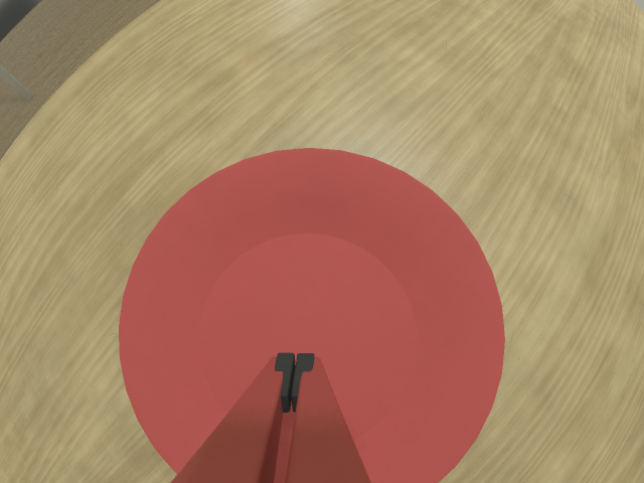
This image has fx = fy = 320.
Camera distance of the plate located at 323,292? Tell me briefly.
Somewhere near 18.6 cm.
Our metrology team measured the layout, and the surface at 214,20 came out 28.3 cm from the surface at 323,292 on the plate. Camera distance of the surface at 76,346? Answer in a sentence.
It's 18.5 cm away.
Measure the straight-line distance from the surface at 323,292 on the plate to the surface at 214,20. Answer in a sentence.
No need to estimate: it's 28.3 cm.
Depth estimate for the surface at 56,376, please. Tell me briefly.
Depth: 17.9 cm.
